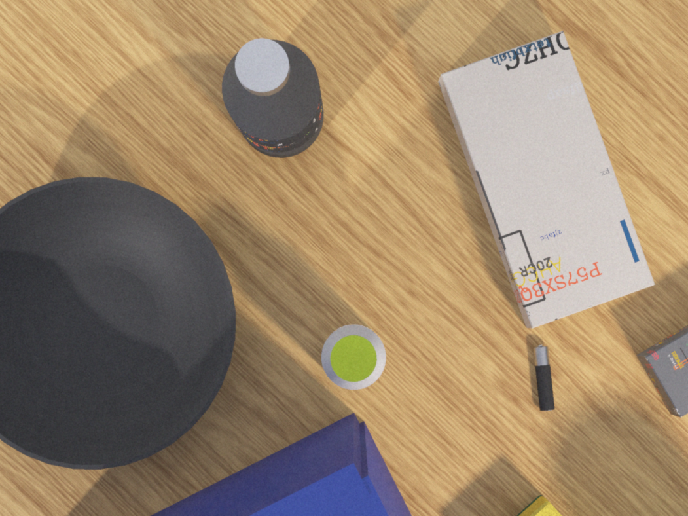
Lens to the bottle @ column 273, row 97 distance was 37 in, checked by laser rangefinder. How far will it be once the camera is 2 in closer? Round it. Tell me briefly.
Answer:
That comes to 35 in.
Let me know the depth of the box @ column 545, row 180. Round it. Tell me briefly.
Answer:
It's 43 in away.
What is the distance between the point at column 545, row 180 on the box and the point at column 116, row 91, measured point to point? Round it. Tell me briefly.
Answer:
12 in
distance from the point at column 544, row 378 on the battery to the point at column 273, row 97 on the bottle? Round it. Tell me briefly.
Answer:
12 in
